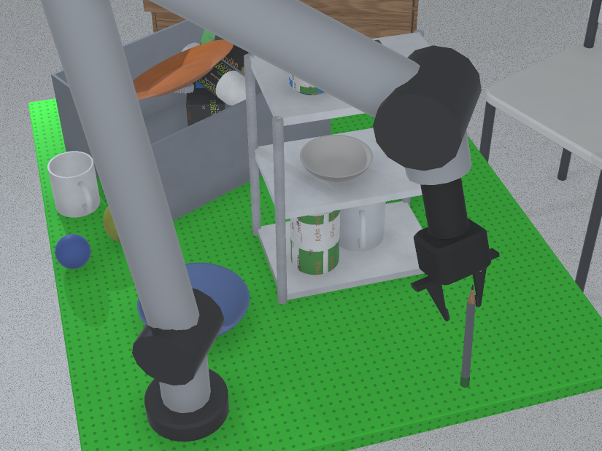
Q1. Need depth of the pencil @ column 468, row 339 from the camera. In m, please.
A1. 1.13 metres

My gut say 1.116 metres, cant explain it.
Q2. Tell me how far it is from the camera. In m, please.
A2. 1.13 metres

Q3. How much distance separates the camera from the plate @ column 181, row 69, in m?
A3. 1.843 metres

